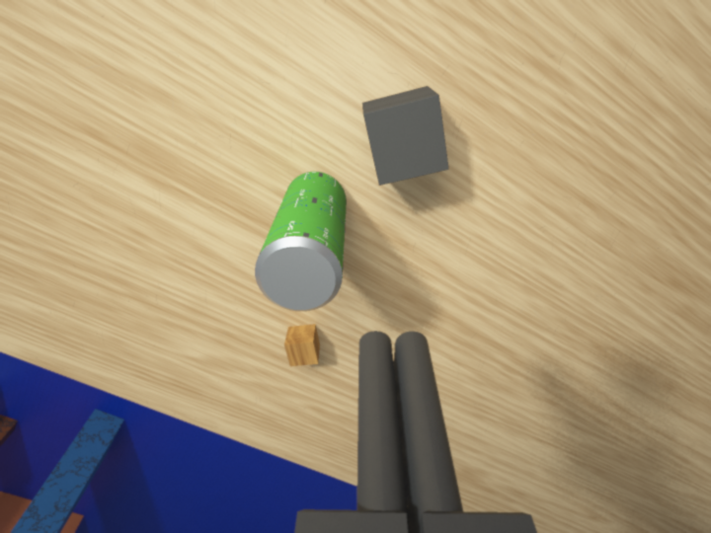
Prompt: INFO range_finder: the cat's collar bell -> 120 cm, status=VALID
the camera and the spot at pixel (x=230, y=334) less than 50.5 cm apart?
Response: Yes

